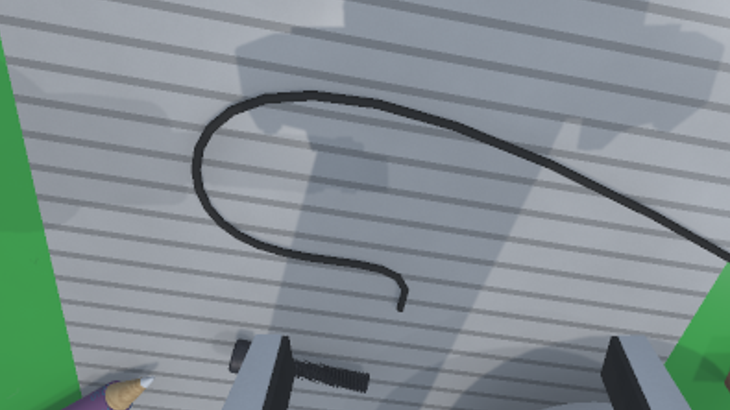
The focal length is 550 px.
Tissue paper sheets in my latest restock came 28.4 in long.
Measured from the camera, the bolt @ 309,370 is 9.7 in away.
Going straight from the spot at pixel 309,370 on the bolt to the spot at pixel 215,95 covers 5 in.
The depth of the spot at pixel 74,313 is 9.9 in.
